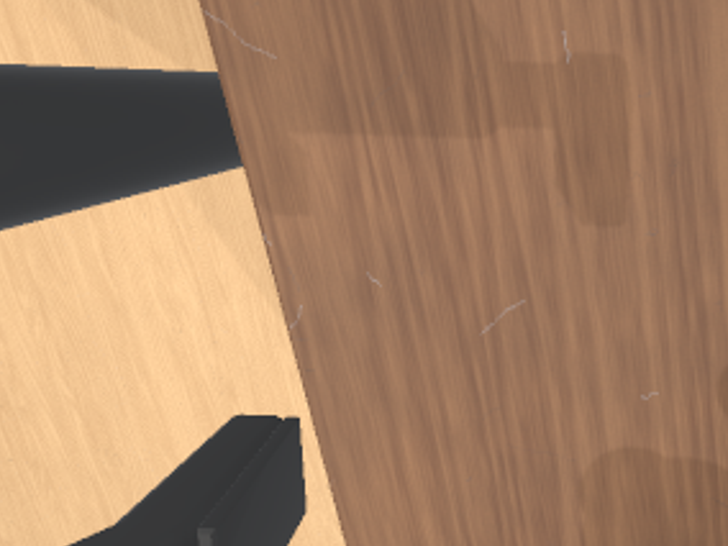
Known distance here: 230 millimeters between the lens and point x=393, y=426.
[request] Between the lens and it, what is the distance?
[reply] 230 millimeters
